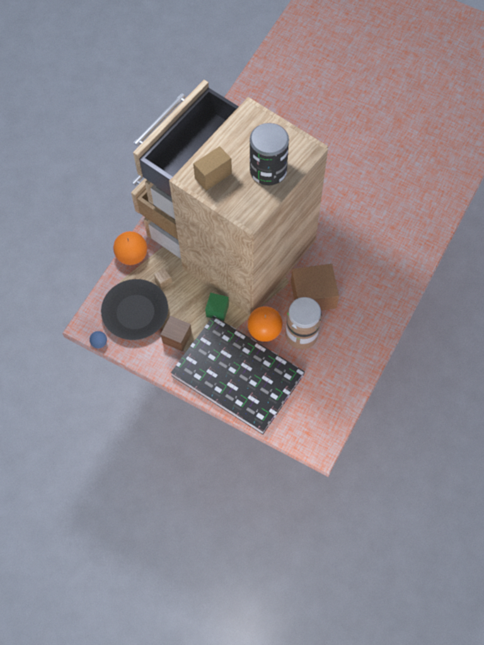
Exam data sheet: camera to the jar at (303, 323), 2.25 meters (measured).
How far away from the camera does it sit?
2.25 meters

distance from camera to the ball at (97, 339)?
Roughly 2.36 meters

